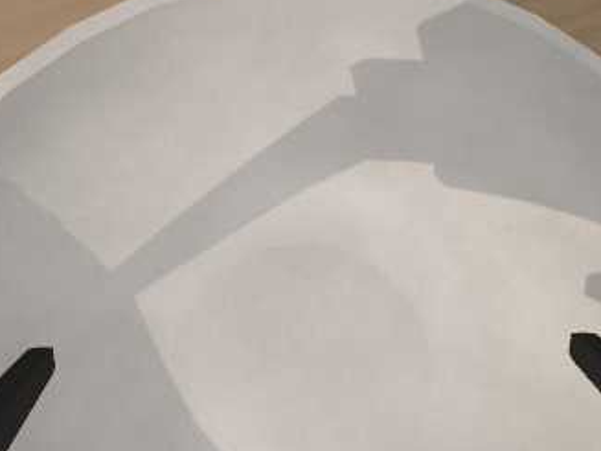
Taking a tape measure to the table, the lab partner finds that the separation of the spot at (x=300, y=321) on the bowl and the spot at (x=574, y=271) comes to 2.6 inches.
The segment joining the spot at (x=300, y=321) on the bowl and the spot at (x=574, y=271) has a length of 2.6 inches.
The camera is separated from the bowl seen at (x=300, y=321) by 5.6 inches.
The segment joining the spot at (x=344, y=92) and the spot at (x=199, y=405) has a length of 3.2 inches.
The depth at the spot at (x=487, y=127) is 5 inches.
